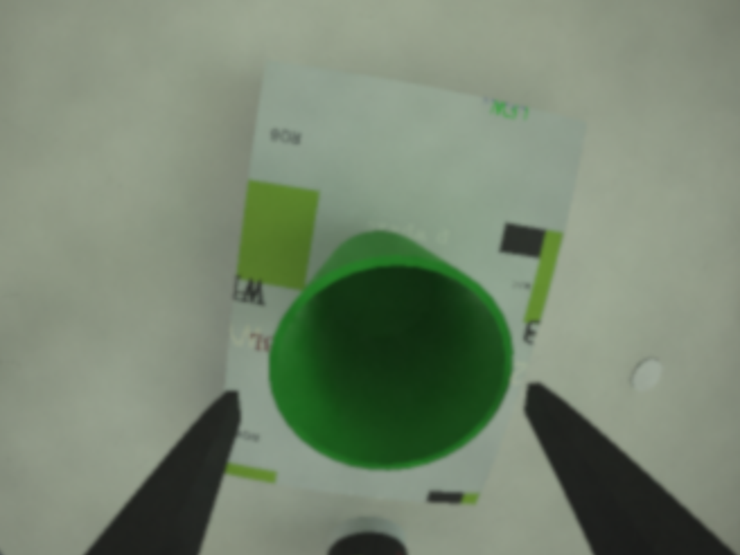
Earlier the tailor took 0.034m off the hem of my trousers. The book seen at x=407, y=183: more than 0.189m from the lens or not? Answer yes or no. yes
